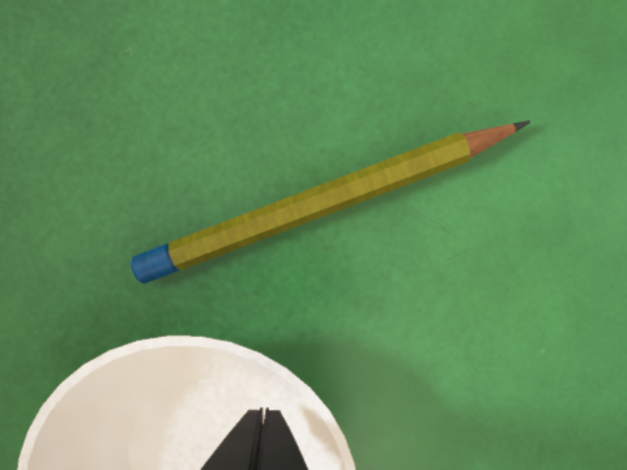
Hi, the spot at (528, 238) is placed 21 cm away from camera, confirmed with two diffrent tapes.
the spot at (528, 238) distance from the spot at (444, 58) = 7.9 cm
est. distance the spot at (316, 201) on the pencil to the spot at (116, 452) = 13.3 cm
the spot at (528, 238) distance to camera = 21 cm
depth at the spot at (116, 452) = 20.9 cm
